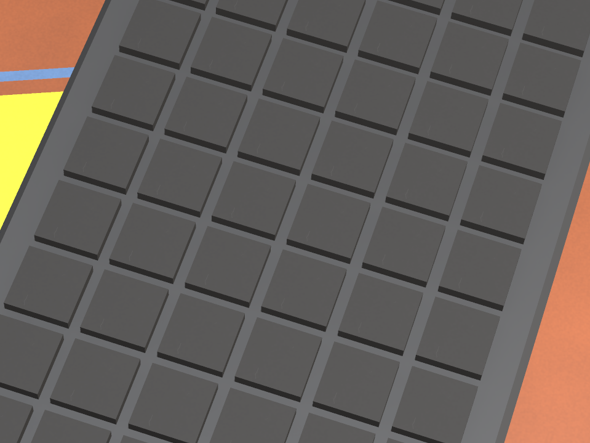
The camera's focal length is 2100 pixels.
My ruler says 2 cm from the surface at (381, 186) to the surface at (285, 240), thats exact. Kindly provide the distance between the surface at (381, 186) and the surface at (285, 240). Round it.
2 cm.
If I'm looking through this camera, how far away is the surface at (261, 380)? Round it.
Roughly 35 cm.
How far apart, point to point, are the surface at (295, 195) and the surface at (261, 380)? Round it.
Roughly 4 cm.
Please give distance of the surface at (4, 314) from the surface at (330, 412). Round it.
Roughly 6 cm.
